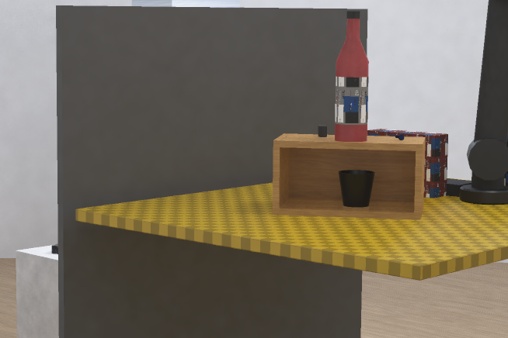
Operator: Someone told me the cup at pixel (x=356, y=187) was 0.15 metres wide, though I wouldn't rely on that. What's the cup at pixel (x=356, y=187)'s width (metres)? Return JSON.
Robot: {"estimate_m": 0.07}
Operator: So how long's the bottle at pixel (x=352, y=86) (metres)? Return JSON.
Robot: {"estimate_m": 0.3}
